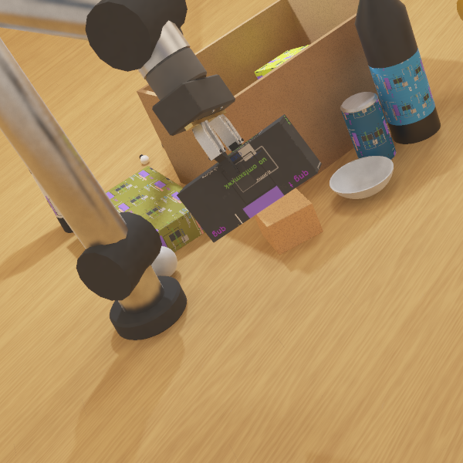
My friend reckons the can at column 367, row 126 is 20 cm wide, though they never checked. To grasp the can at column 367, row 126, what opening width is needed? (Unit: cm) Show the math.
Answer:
Depth: about 148.0 cm
Edge pixels: (350, 134), (385, 123)
Span in the image = sqrt((385 - 350)^2 + (134 - 123)^2) = 37 px
Focal length: about 850 px
True span = depth * span in the image / focal length = 148.0 * 37 / 850 = 6.4 cm
